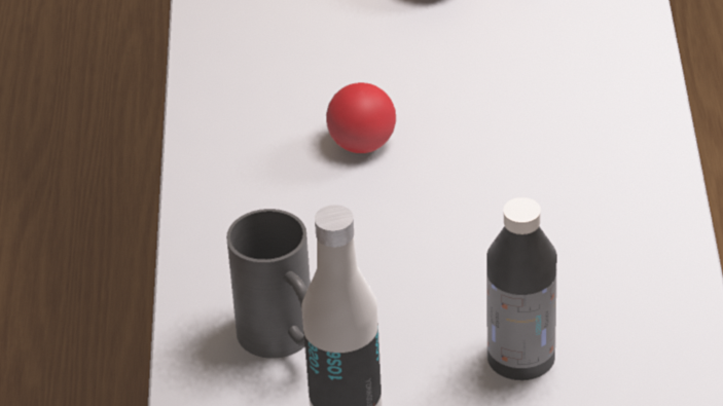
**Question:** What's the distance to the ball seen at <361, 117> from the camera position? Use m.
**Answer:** 2.27

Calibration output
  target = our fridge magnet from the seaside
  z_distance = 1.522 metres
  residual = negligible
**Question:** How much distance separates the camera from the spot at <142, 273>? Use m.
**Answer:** 3.3

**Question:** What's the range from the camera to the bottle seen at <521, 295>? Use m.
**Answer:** 2.01

